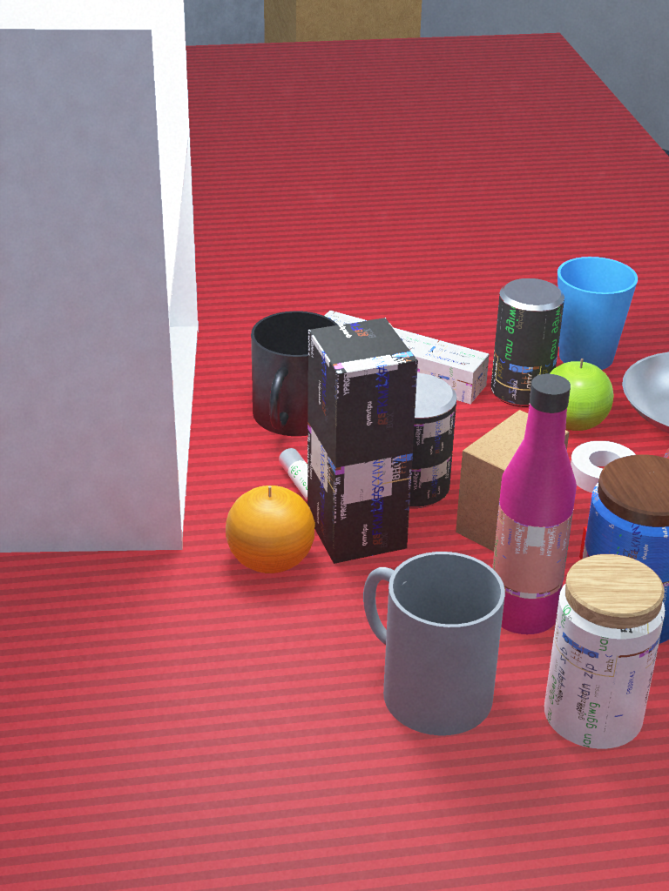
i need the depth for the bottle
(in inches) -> 43.6
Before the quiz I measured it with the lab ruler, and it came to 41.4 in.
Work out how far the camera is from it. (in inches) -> 41.4
